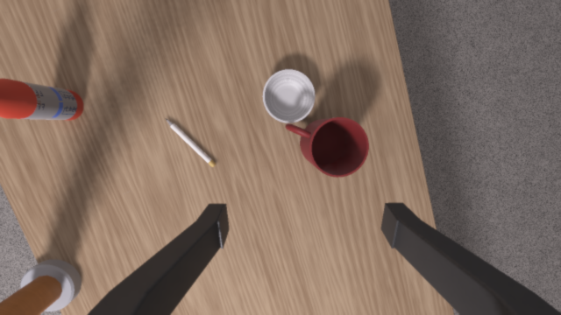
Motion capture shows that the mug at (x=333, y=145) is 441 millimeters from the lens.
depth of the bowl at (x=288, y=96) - 425 millimeters
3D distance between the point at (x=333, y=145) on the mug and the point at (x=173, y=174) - 291 millimeters
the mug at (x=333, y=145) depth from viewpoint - 441 millimeters
